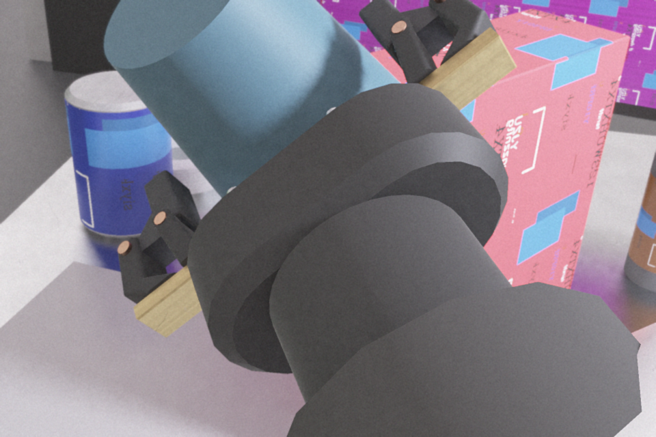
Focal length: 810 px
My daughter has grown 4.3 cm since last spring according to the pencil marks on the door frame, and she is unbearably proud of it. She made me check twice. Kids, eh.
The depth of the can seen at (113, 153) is 58.1 cm.
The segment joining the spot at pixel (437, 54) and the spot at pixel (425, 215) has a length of 20.1 cm.
